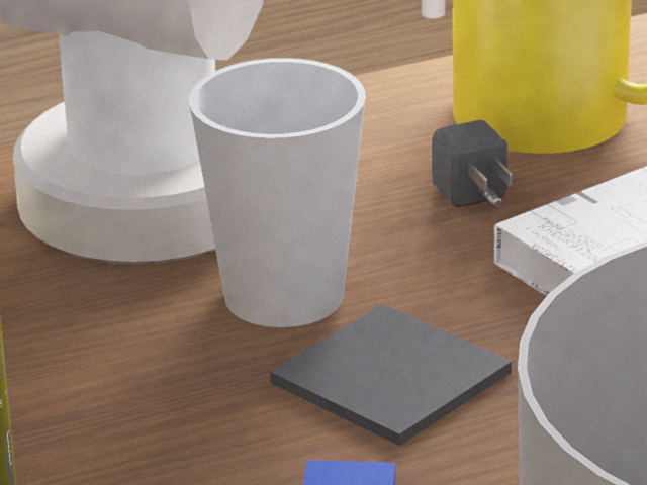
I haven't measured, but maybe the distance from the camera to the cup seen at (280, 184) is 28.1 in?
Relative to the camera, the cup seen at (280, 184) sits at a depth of 43.6 in.
